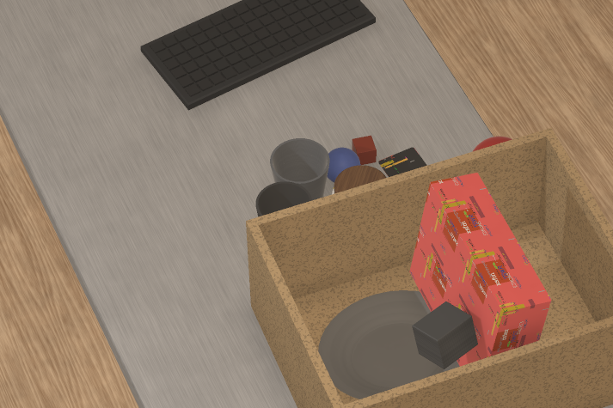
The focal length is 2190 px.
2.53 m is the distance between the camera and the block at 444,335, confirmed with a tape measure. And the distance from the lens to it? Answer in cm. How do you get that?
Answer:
Depth: about 253.0 cm, as given
No estimate is needed, so the answer is 253.0 cm.
